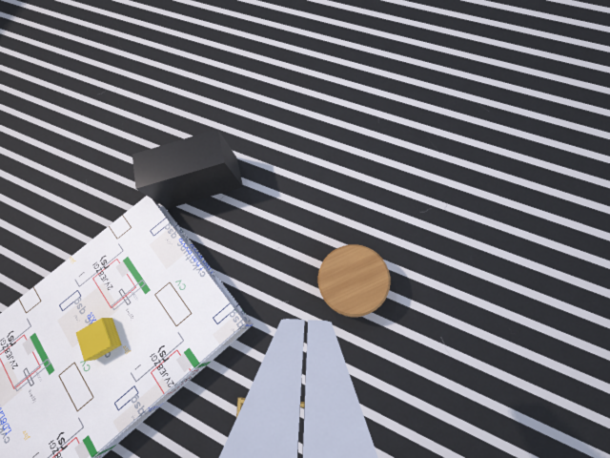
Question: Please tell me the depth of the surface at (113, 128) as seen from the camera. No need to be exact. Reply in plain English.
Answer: 30 cm or so.

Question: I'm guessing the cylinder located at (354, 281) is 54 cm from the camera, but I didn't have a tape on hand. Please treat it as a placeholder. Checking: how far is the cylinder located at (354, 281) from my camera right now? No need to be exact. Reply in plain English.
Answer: I'd say 21 cm.

